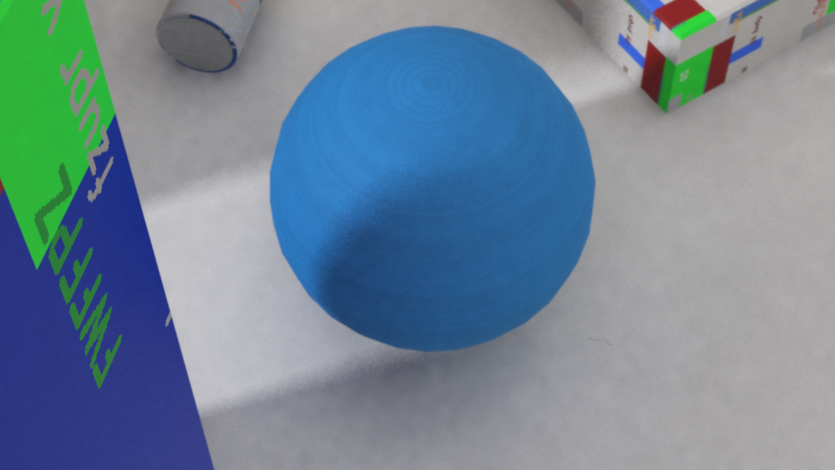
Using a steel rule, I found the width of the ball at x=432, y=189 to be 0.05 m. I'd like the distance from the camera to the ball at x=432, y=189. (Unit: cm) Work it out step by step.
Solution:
True size = 5.0 cm (given)
Edge pixels: (275, 230), (588, 146)
Size in the image = sqrt((588 - 275)**2 + (230 - 146)**2) = 324 px
Focal length ~ 1480 px
Distance from the camera = focal length * true size / size in the image = 1480 * 5.0 / 324 = 22.8 cm
